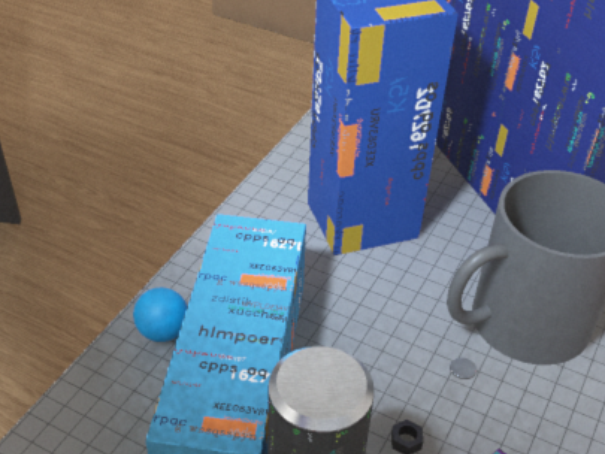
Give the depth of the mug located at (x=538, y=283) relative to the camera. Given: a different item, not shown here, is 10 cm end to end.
54.9 cm

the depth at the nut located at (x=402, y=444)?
53.3 cm

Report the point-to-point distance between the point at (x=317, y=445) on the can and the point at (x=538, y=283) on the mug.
21.6 cm

